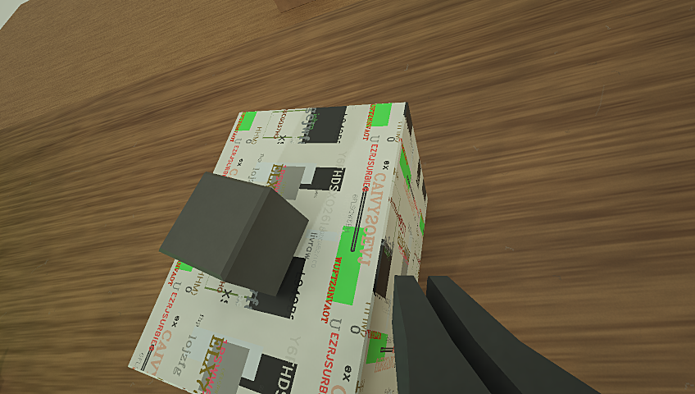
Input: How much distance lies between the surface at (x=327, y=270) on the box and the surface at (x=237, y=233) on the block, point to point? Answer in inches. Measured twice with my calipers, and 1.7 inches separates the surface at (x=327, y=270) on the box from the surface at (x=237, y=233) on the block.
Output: 1.7 inches
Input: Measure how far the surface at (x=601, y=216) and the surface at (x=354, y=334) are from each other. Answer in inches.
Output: 8.3 inches
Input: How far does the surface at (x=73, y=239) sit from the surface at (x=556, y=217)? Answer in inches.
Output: 21.9 inches
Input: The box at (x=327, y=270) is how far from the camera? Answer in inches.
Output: 5.2 inches
